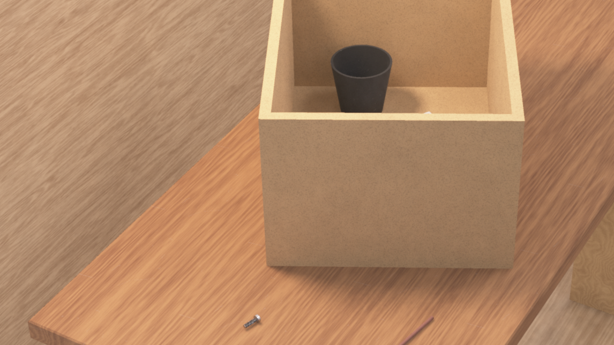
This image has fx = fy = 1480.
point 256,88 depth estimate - 251 cm
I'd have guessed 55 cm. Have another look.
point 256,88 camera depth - 251 cm
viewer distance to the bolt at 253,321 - 172 cm
